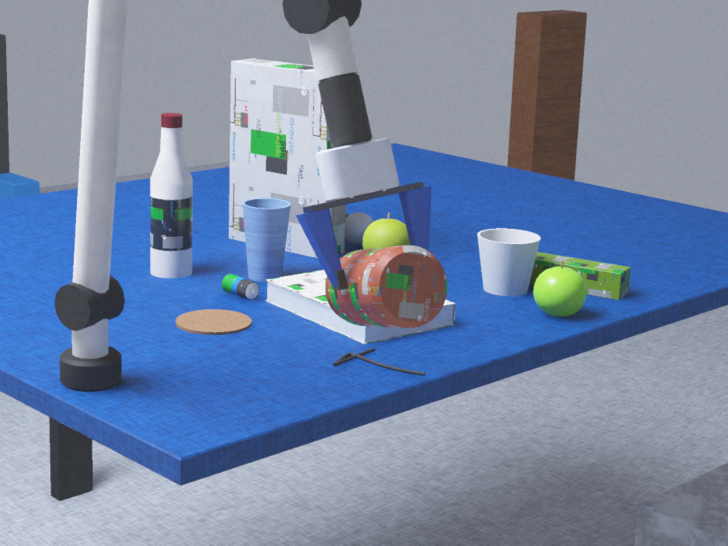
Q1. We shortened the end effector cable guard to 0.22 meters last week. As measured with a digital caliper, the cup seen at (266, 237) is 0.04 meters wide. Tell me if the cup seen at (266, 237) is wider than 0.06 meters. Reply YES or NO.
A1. NO

